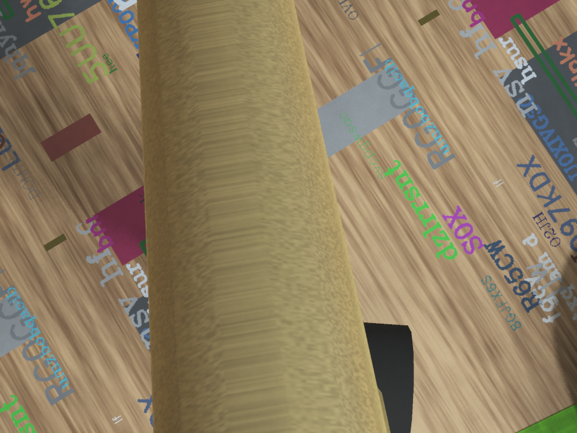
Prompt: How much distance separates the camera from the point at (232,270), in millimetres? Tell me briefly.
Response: About 207 mm from the camera.

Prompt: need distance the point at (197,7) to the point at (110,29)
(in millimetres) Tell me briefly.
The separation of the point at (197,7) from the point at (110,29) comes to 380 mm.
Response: Straight line: 380 mm.

